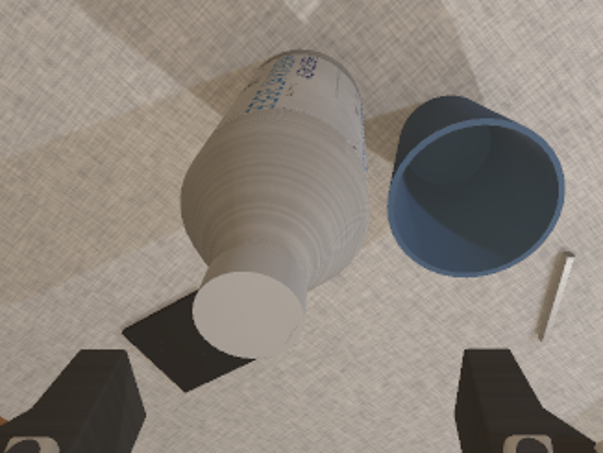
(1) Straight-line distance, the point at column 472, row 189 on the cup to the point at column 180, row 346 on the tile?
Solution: 9.7 inches
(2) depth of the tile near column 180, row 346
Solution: 15.8 inches
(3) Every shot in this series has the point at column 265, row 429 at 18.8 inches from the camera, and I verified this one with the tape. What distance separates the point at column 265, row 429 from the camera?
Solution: 18.8 inches
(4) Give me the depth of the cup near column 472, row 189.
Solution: 12.8 inches
